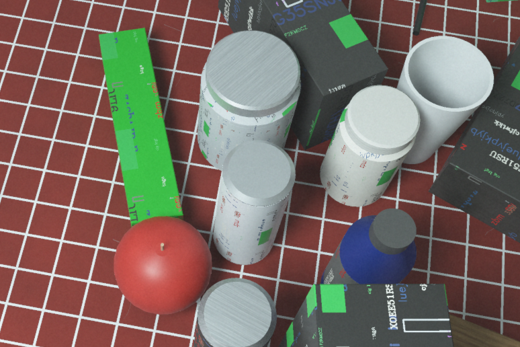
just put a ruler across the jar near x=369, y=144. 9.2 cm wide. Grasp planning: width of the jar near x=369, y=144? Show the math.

True span = 9.2 cm (as stated)
So the width is 9.2 cm.
